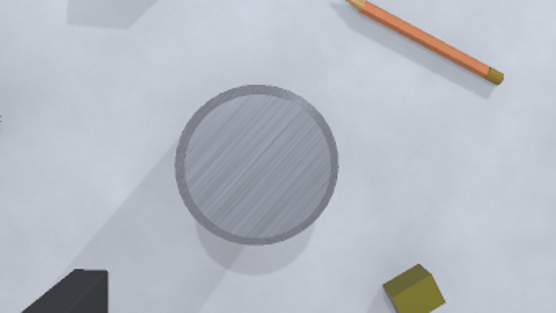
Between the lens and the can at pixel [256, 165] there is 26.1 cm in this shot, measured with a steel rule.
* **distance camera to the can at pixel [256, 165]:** 26.1 cm
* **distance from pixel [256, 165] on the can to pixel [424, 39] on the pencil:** 16.8 cm
